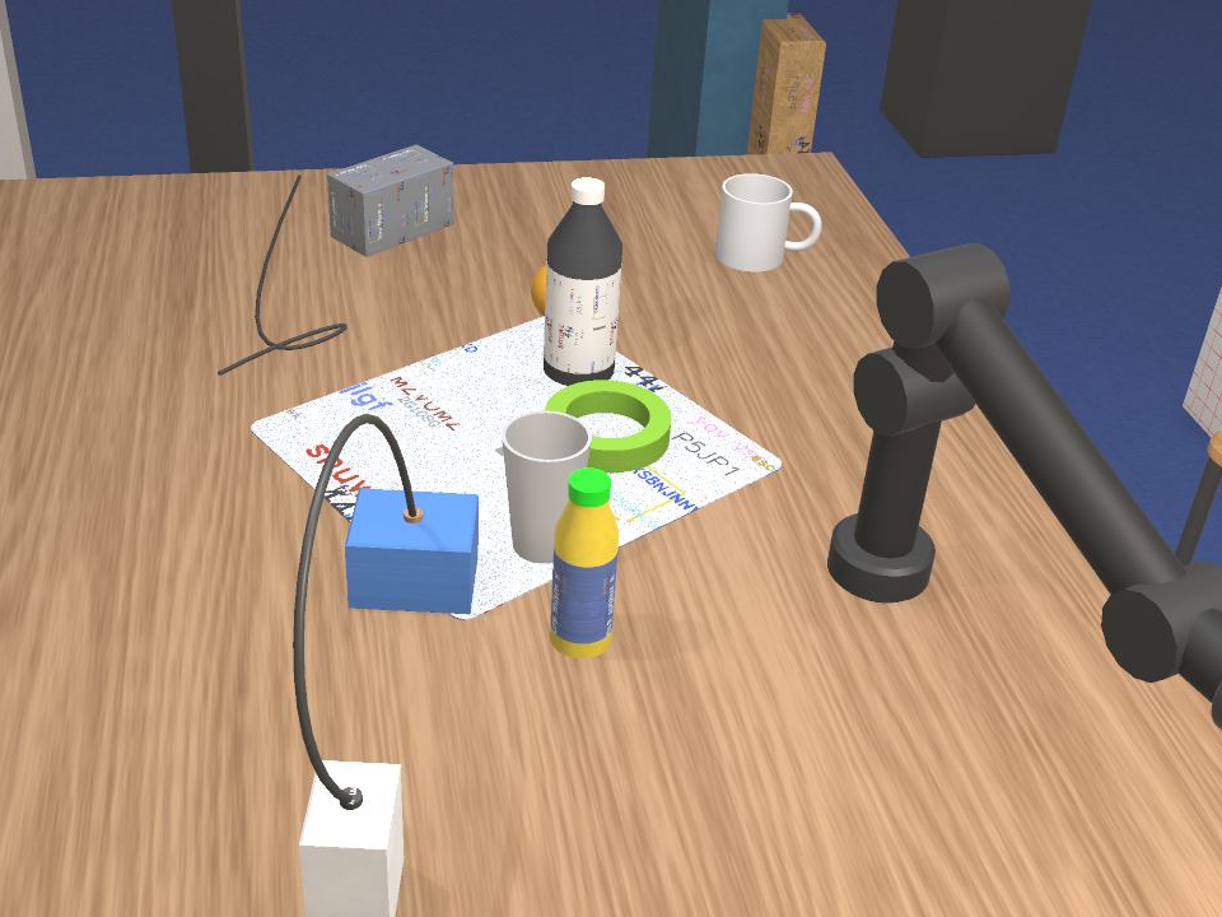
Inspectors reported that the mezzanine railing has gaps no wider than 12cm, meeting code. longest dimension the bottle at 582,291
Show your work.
Depth ≈ 138.9 cm
Edges: (577, 383), (588, 177)
Size in the image = √((588 - 577)² + (383 - 177)²) = 206 px
Focal length ≈ 1510 px
True size = depth · size in the image / focal length = 138.9 · 206 / 1510 = 18.9 cm
